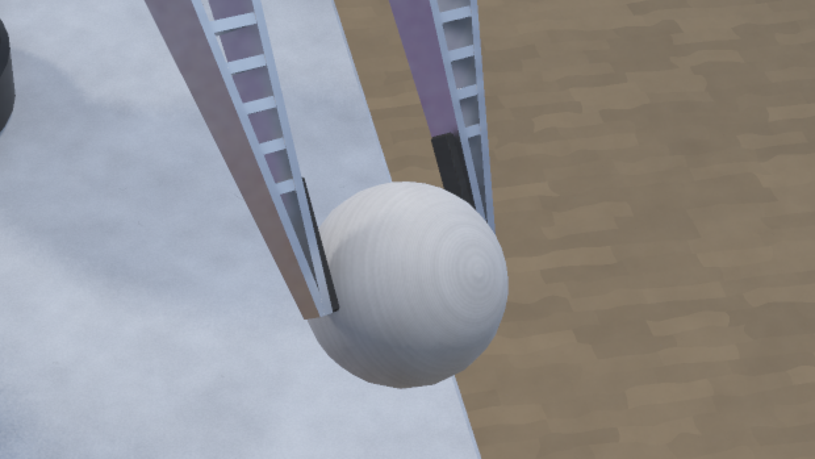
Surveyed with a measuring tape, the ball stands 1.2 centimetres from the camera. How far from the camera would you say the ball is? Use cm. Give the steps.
1.2 centimetres can't be right, so I'll go by the picture.
True size ~ 3.6 cm
Edge pixels: (331, 276), (506, 296)
Size in pixels = sqrt((506 - 331)**2 + (296 - 276)**2) = 176 px
Focal length ~ 2120 px
Distance from the camera = focal length * true size / size in pixels = 2120 * 3.6 / 176 = 43.4 cm
